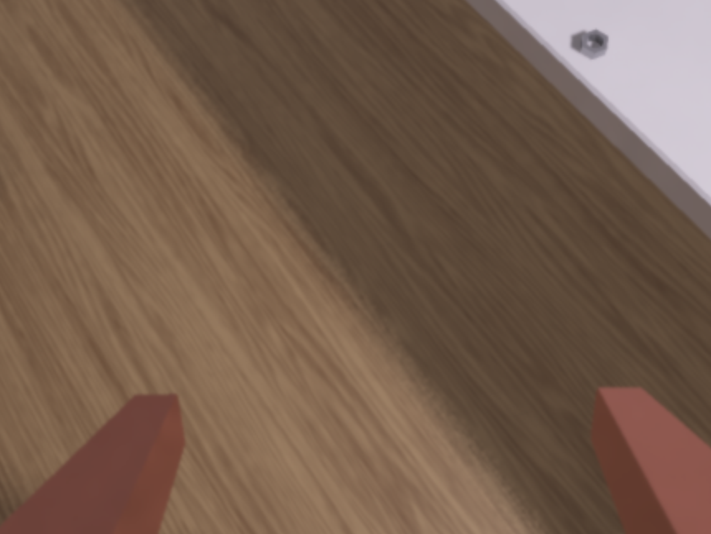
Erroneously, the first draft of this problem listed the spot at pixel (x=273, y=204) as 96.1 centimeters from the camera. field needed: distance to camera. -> 124.5 centimeters
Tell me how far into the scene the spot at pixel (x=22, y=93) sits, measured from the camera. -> 136.7 centimeters
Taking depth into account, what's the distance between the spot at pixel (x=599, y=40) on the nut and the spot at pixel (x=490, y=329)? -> 82.2 centimeters
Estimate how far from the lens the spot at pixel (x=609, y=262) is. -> 114.9 centimeters
